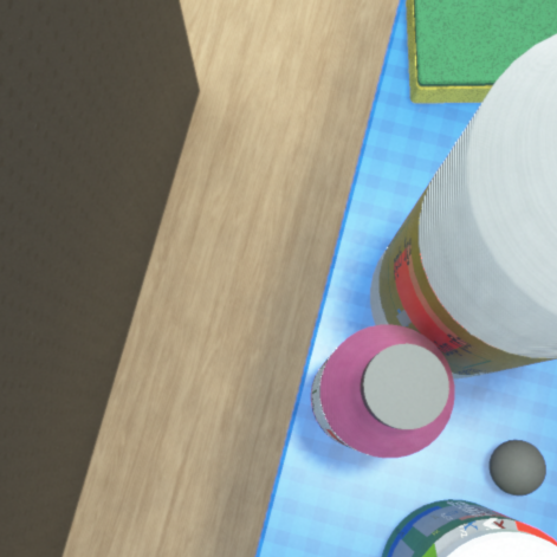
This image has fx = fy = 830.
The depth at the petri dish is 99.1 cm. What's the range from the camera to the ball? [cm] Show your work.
Actual size ~ 2.7 cm
Opposite edges: (497, 447), (538, 488)
Size in pixels = sqrt((538 - 497)**2 + (488 - 447)**2) = 58 px
Depth = focal length * actual size / size in pixels = 830 * 2.7 / 58 = 38.6 cm
